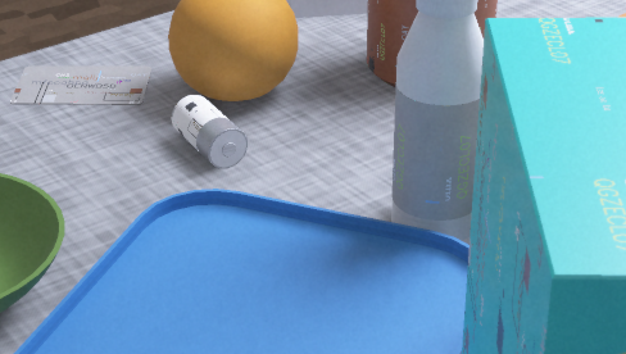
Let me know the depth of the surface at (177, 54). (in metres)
0.827 metres.
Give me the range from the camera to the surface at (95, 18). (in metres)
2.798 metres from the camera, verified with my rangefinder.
2.798 metres.
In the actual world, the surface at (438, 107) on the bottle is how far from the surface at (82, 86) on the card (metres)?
0.276 metres.
